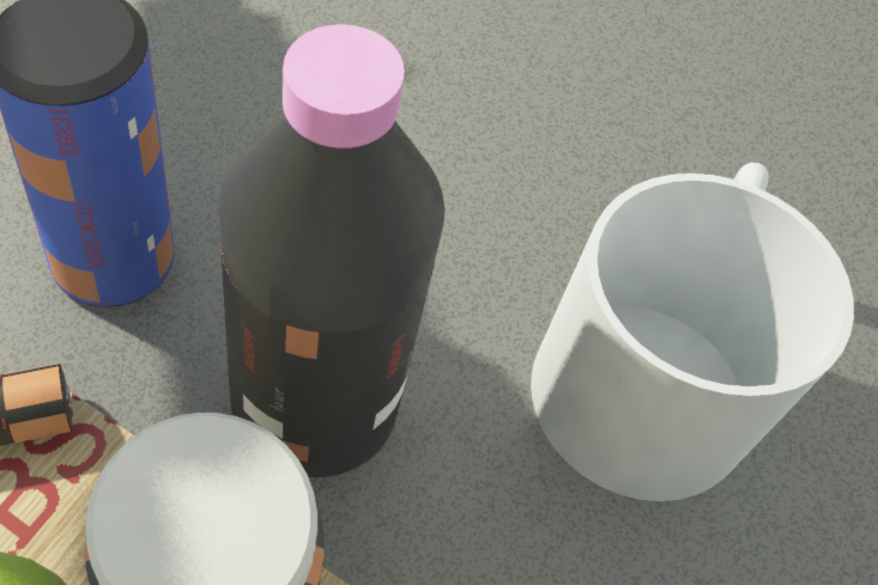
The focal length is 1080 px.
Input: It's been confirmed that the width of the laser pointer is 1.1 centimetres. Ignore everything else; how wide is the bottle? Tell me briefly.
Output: The bottle: about 6.2 centimetres.
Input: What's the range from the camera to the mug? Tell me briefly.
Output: 43 centimetres from the camera.
